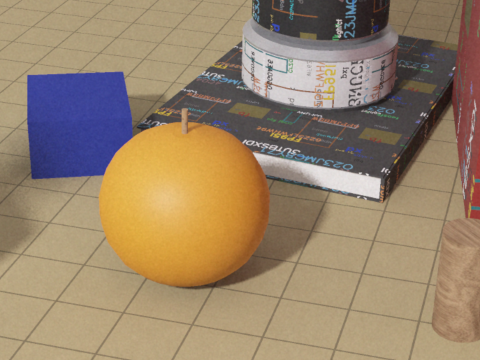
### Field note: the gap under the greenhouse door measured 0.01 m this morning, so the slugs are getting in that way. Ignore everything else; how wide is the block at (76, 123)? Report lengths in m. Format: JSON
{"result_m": 0.05}

